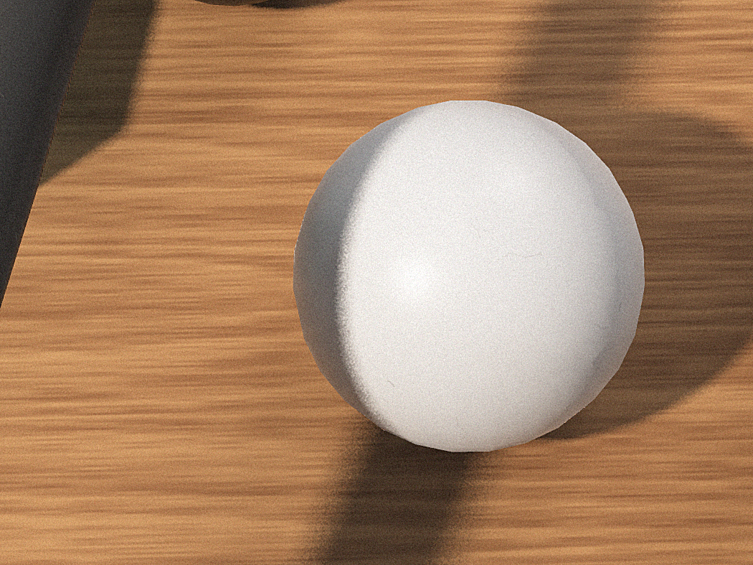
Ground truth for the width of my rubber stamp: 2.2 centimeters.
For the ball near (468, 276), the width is 6.5 centimeters.
